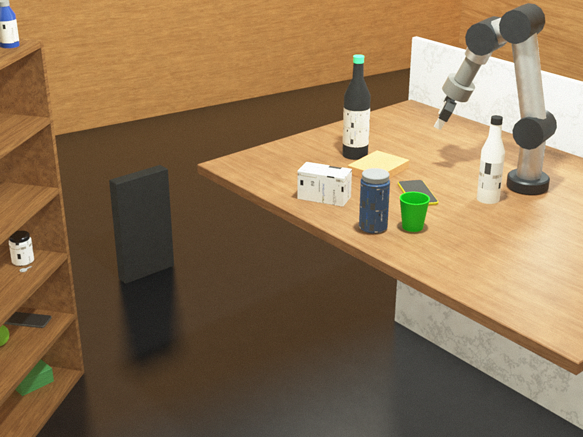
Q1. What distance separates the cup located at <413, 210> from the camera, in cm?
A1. 217 cm.

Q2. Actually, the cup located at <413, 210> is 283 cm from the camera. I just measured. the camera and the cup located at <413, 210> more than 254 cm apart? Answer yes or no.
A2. Yes.

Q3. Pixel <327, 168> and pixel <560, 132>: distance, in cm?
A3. 103 cm.

